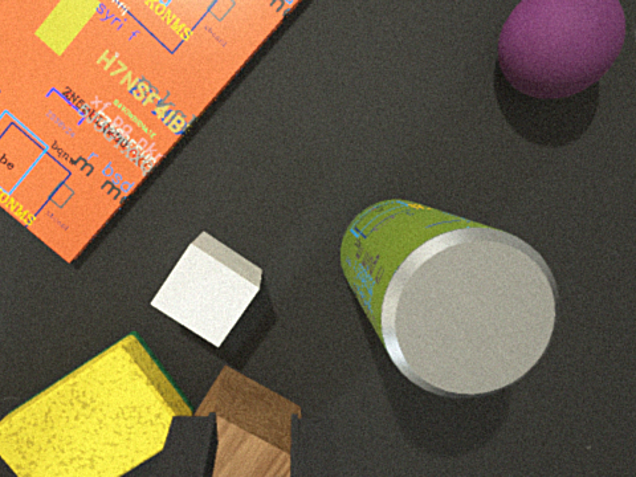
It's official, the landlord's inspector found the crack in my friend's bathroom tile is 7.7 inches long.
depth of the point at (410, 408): 12.2 inches
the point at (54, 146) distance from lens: 10 inches
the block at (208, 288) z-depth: 9.5 inches
